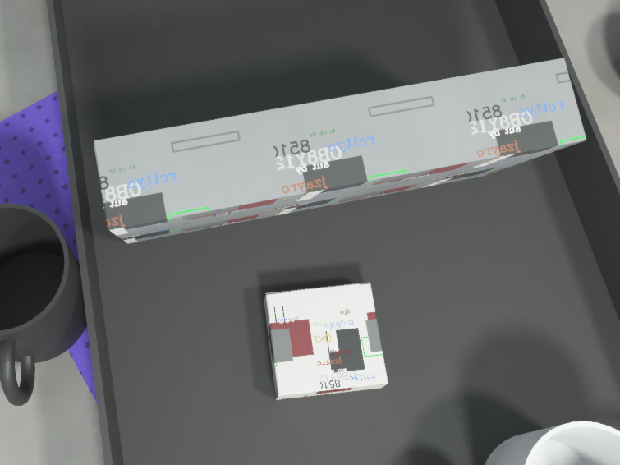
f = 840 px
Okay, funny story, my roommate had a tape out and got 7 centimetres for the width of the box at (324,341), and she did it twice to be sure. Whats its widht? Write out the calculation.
True size: about 7.0 cm (from the question)
Answer: 7.0 cm
